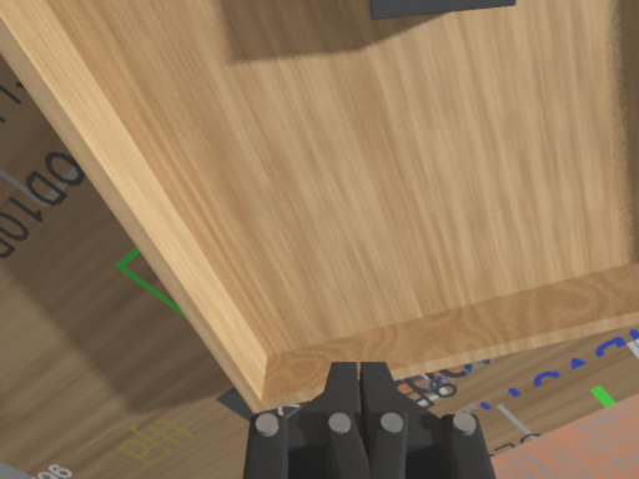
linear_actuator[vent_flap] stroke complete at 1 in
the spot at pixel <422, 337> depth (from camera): 7 in.
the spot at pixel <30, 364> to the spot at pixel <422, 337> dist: 6 in.
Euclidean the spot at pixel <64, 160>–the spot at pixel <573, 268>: 7 in.
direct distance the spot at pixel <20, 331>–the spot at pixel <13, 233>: 2 in.
